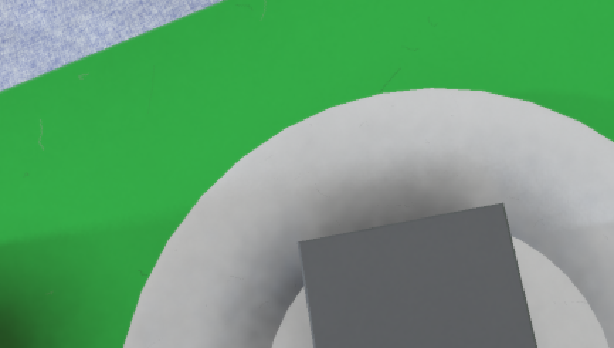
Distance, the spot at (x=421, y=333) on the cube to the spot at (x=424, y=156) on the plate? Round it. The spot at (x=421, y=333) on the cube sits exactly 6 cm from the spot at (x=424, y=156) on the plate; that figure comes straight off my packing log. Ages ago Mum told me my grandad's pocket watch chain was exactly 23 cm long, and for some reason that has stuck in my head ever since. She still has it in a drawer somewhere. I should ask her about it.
6 cm.
